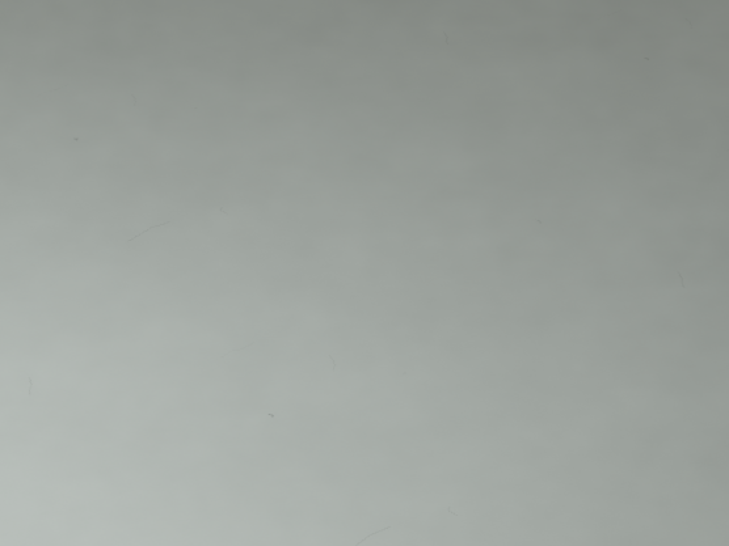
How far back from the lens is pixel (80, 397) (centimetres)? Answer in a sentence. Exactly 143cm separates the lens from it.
The camera is 143cm from pixel (80, 397).

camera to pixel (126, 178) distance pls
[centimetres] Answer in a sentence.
The camera is 161cm from pixel (126, 178).

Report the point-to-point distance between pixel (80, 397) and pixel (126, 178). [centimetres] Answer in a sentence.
It comes to 20cm.

